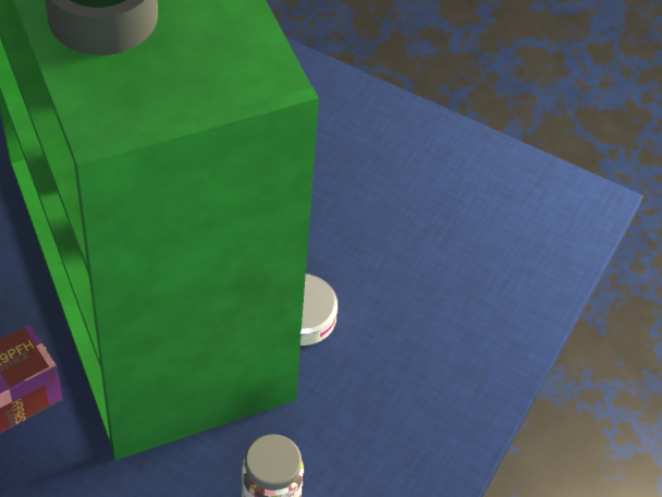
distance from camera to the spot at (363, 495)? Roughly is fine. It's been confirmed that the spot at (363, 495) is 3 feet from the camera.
3 feet
